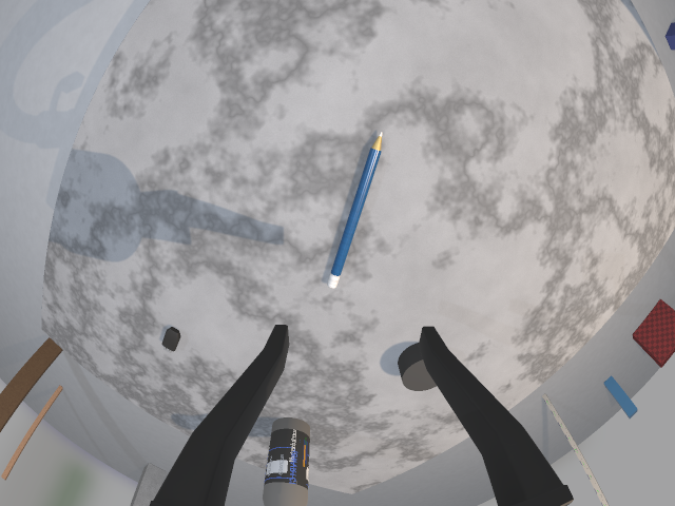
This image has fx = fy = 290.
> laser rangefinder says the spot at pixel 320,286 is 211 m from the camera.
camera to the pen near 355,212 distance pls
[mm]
roughly 182 mm
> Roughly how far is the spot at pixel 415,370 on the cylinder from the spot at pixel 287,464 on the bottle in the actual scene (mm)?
roughly 151 mm
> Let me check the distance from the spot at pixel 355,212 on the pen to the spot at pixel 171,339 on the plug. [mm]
roughly 192 mm
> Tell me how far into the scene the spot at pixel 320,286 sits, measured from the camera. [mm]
I think there's been a mix-up: it looks like 211 mm, not 211 m.
